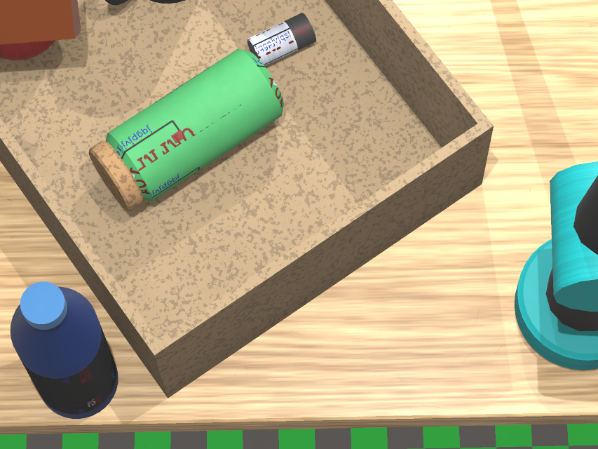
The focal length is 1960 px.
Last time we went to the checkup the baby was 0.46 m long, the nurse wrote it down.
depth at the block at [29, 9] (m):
1.49
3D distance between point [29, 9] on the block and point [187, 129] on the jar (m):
0.15
